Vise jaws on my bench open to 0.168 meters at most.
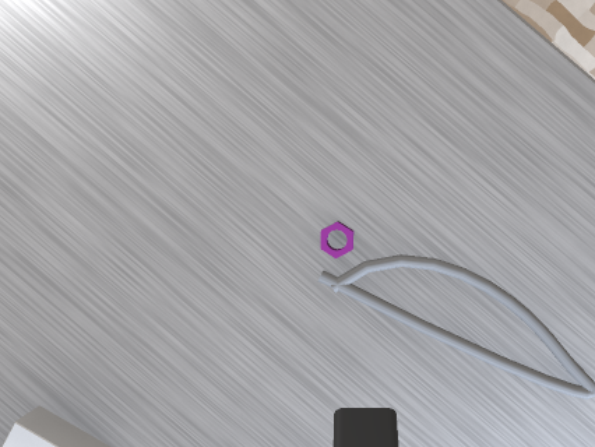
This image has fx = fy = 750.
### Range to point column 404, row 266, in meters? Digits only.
0.375

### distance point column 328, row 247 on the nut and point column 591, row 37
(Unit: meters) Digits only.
0.862

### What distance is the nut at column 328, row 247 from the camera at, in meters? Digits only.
0.376

